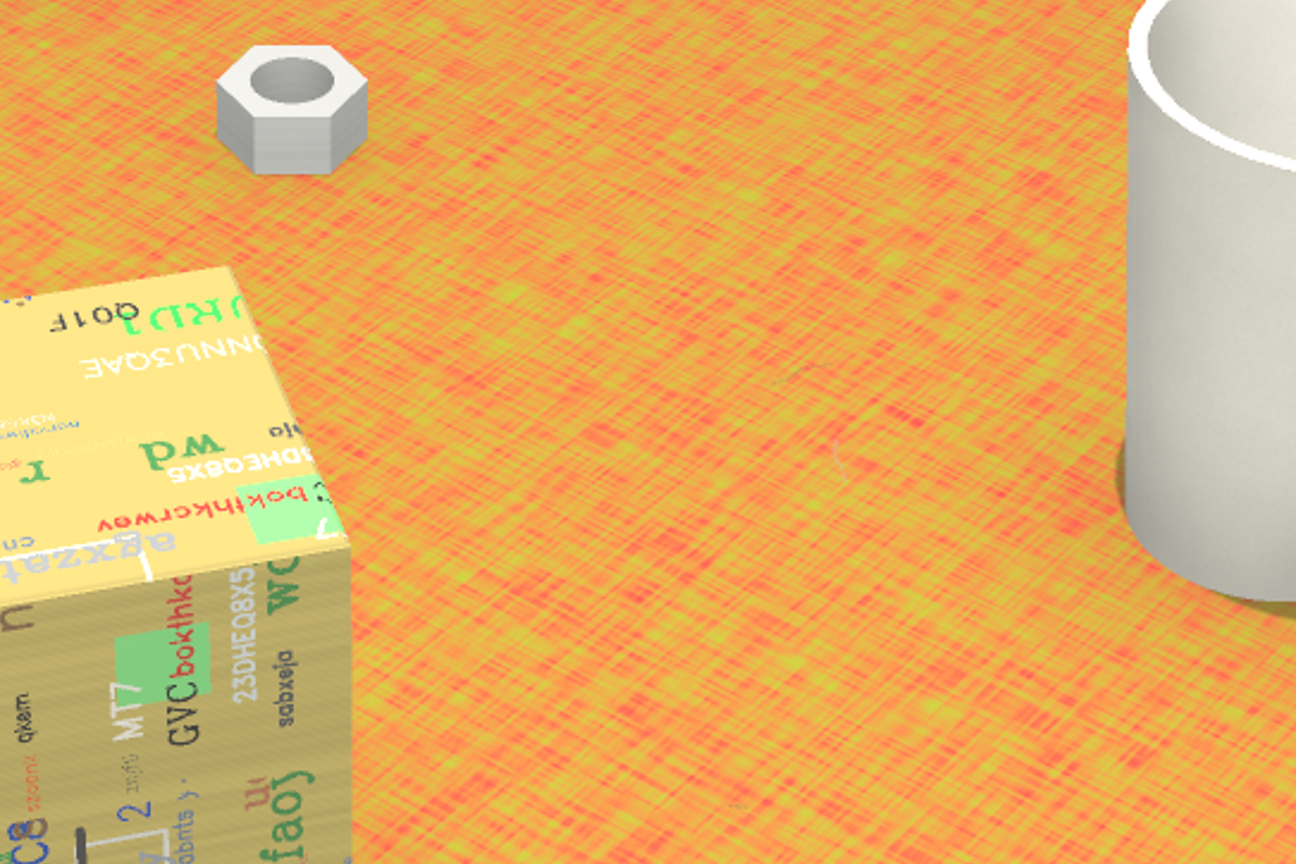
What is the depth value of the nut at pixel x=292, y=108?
around 83.5cm
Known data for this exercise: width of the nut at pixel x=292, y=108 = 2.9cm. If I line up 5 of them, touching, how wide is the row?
14.5cm
